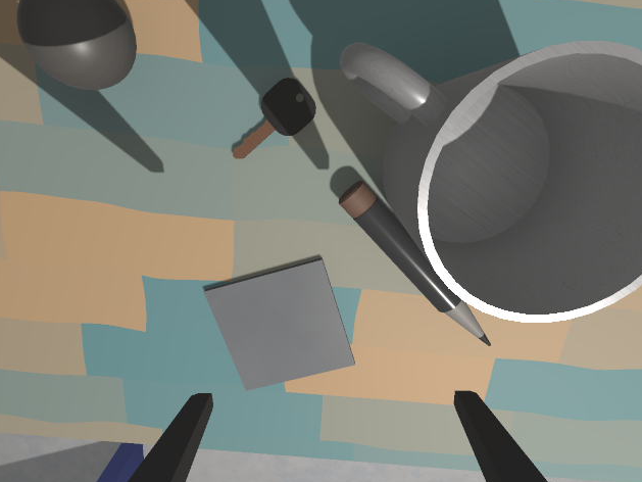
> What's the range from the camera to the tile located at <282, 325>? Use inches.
8.4 in
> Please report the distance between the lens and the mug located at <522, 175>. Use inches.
7.3 in
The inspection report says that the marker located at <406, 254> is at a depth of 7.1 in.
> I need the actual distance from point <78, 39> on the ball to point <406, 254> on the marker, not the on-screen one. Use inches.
6.2 in
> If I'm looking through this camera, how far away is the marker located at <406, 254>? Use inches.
7.1 in
